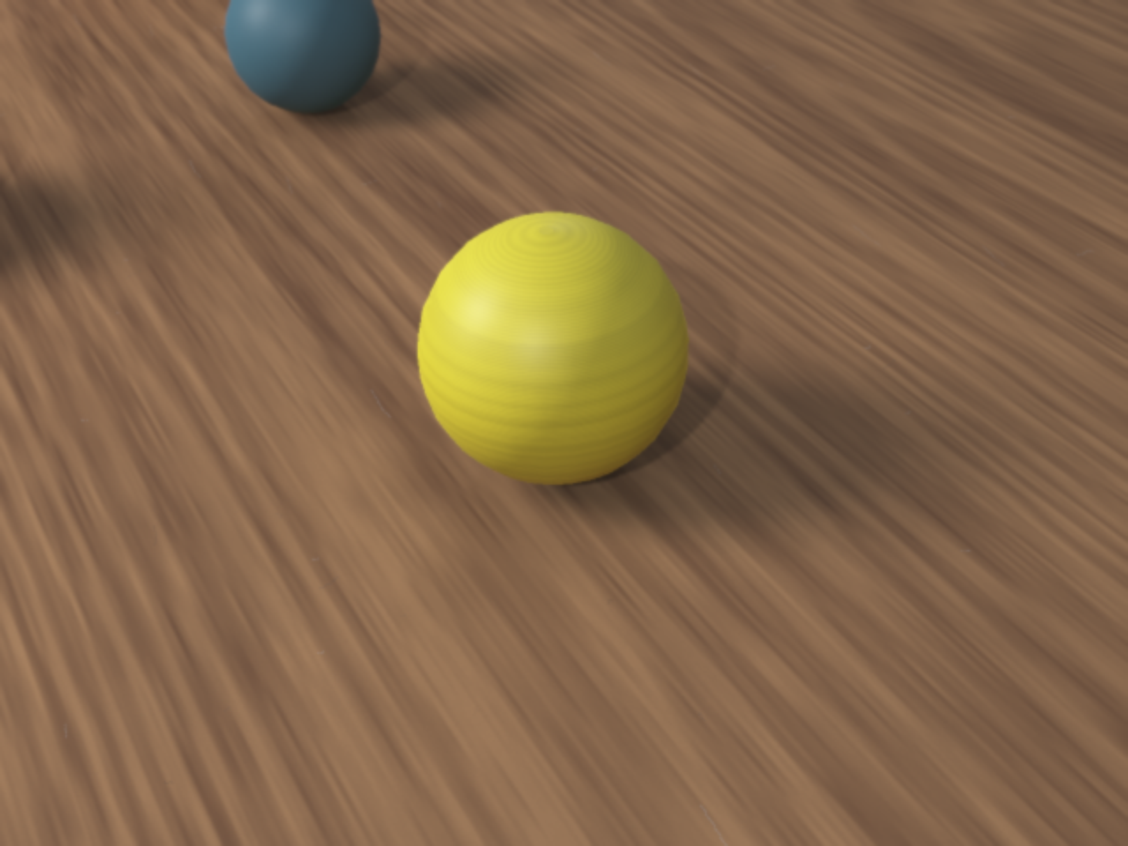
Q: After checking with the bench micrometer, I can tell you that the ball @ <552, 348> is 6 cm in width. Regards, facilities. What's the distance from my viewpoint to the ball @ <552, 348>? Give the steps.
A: True size ≈ 6.0 cm (your figure)
Opposite edges: (458, 443), (648, 254)
Size in pixels = sqrt((648 - 458)^2 + (443 - 254)^2) = 268 px
Focal length ≈ 1480 px
Distance from the camera = focal length * true size / size in pixels = 1480 * 6.0 / 268 = 33.1 cm
